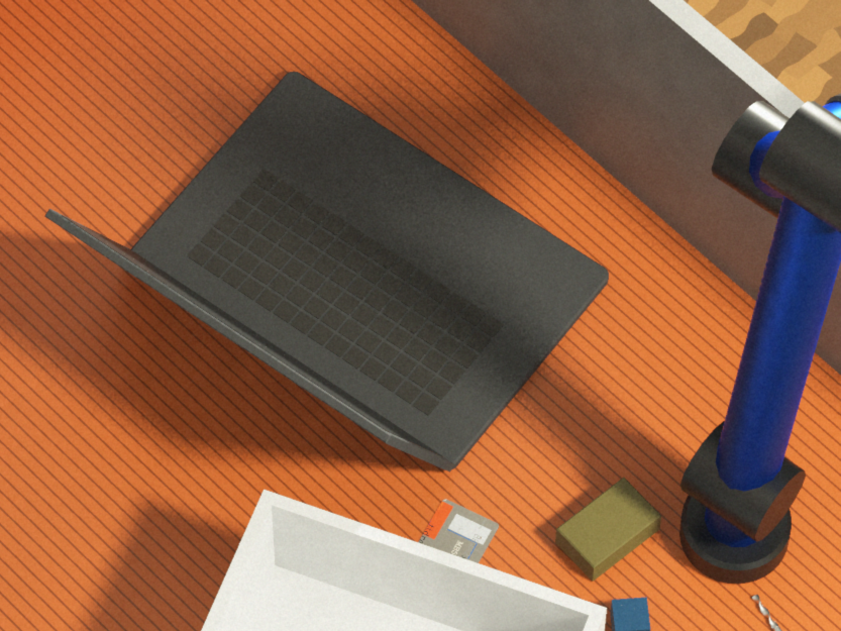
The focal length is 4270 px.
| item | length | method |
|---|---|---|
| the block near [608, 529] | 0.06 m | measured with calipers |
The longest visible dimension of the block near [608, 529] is 0.06 m.
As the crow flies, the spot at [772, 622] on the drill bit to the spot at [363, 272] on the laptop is 0.36 m.
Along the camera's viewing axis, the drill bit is 2.67 m out.
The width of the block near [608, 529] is 0.04 m.
